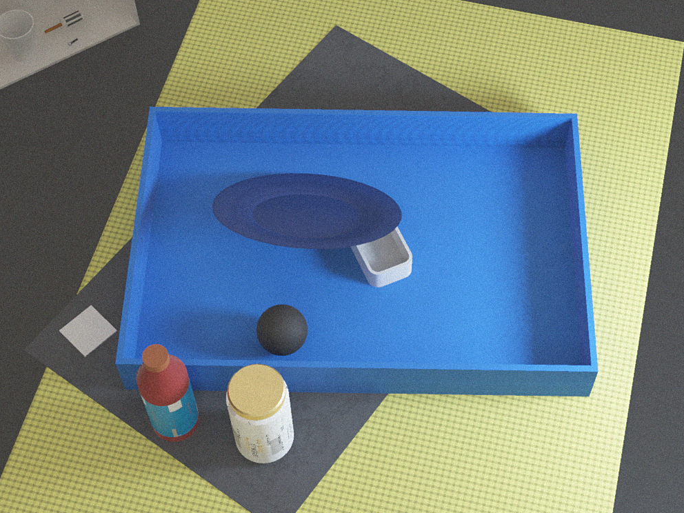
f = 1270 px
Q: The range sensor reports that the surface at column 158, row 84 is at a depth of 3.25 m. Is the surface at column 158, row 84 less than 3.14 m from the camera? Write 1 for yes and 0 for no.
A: 0
